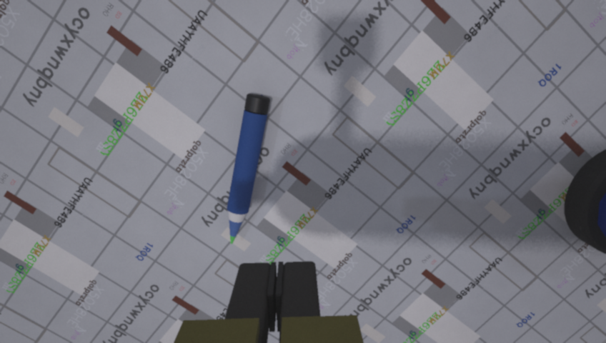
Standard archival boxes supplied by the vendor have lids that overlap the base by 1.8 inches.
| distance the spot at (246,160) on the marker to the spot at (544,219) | 9.6 inches |
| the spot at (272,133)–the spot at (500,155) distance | 6.9 inches |
